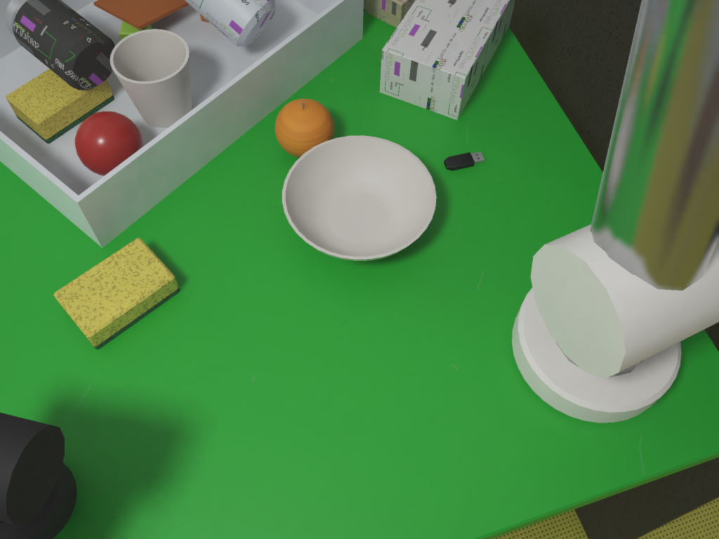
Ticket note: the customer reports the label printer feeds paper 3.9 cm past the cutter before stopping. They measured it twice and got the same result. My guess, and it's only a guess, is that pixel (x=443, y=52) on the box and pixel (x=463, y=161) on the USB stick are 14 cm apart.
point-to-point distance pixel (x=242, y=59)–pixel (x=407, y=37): 20.1 cm
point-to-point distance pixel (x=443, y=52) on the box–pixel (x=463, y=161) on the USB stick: 11.9 cm
